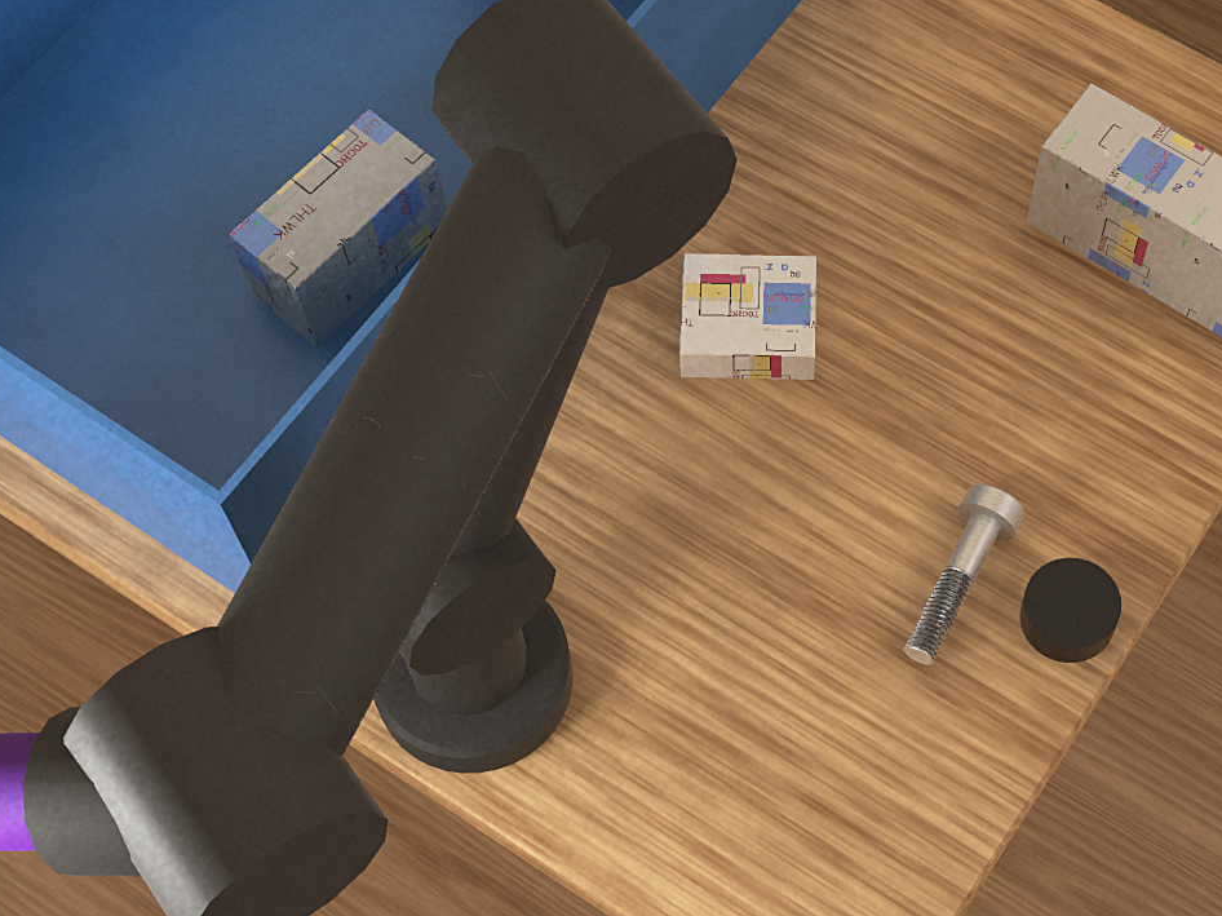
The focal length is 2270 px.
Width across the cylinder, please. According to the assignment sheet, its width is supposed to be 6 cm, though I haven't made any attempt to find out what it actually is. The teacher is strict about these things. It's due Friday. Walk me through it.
Distance ≈ 134.1 cm
Endpoints: (1025, 595), (1114, 625)
Span in the image = √((1114 - 1025)² + (625 - 595)²) = 94 px
True span = distance · span in the image / focal length = 134.1 · 94 / 2270 = 5.6 cm
